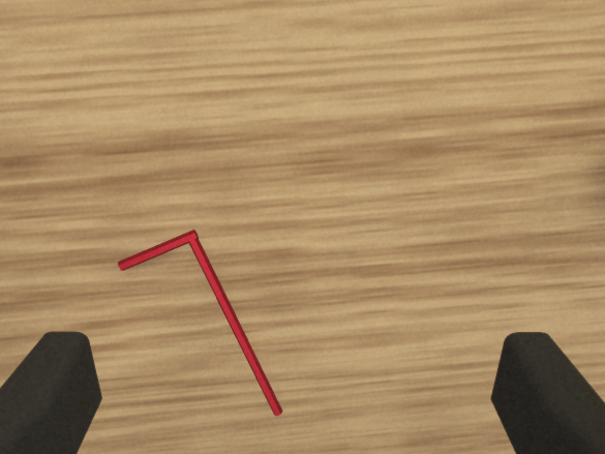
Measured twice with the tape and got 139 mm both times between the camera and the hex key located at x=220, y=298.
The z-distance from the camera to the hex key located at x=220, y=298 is 139 mm.
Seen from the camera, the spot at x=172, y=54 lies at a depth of 124 mm.
